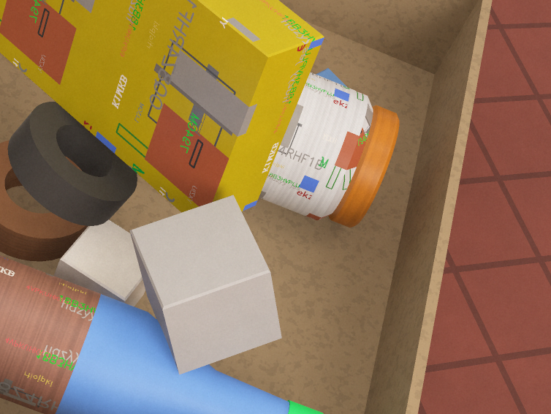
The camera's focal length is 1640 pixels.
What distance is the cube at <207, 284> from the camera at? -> 70.2 cm
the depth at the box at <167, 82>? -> 73.7 cm
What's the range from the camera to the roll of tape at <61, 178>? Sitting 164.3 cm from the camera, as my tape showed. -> 164.3 cm
